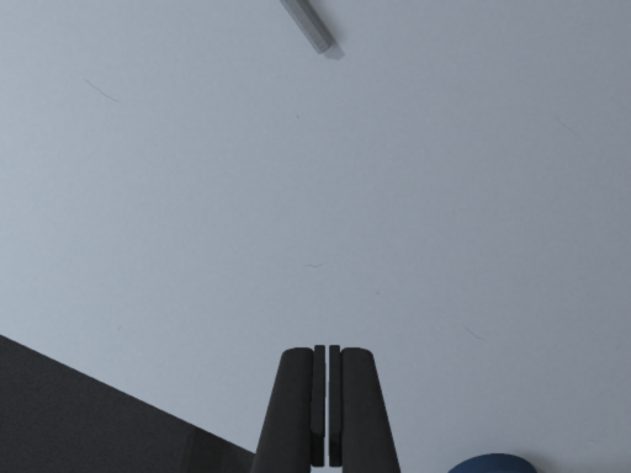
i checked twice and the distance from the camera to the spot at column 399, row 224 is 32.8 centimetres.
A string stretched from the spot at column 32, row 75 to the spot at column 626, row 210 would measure 35.6 centimetres.
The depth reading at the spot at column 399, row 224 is 32.8 centimetres.
